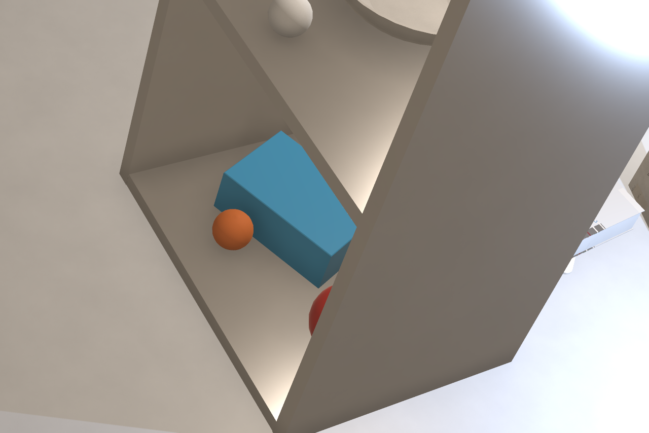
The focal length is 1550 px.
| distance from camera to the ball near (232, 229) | 158 cm |
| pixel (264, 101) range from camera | 167 cm |
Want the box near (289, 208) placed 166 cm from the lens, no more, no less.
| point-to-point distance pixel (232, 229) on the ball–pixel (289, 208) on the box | 6 cm |
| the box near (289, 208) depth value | 159 cm |
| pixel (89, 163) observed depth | 166 cm |
